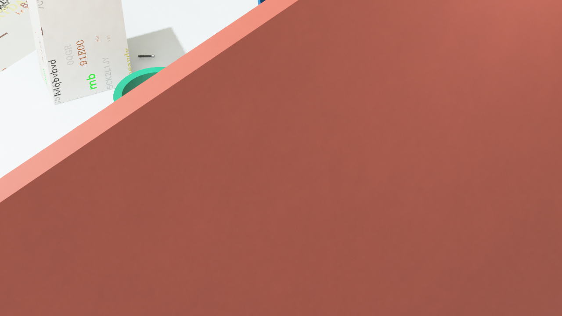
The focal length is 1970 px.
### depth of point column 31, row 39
3.58 meters.

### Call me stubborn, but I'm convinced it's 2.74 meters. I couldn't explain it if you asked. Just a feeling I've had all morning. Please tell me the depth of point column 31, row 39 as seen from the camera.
3.58 meters.

